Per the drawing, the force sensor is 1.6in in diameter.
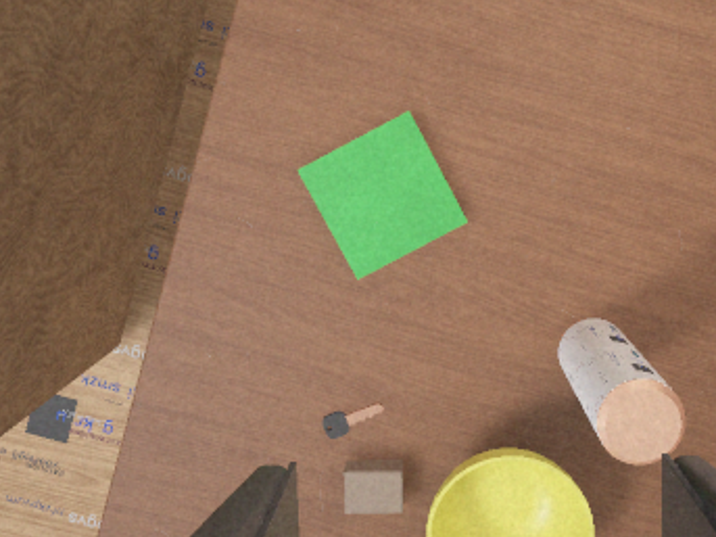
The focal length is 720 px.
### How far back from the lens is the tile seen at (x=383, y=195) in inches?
21

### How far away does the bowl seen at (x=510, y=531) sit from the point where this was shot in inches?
23.1

